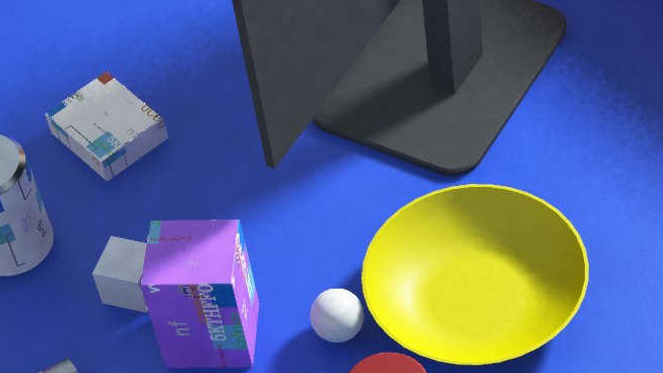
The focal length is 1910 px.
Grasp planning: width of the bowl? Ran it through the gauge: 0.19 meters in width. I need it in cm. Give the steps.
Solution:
Actual size: about 19.0 cm (from the question)
No estimate is needed, so the answer is 19.0 cm.
